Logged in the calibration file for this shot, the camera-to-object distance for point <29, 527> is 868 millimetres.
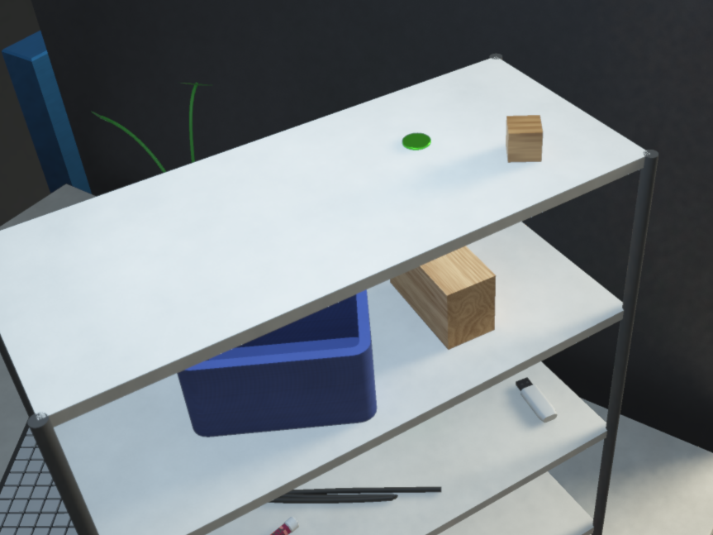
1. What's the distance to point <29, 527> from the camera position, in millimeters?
868
